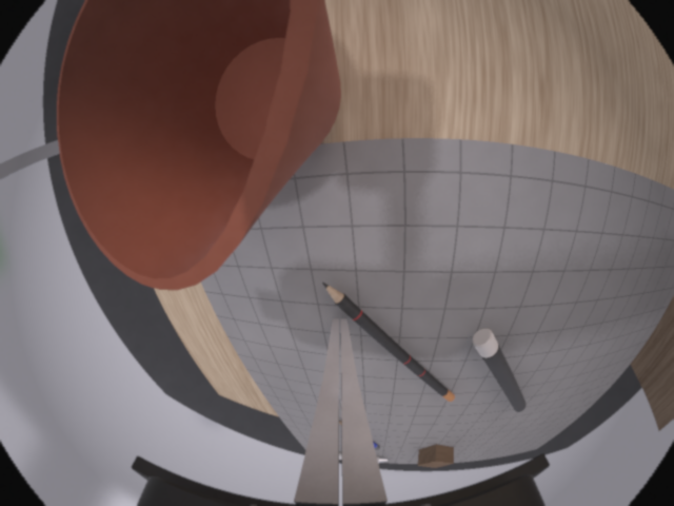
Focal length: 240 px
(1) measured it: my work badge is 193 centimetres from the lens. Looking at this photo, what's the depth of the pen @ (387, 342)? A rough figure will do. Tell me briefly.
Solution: Its depth is about 13 centimetres.
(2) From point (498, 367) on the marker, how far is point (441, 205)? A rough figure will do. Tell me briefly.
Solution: Straight line: 11 centimetres.
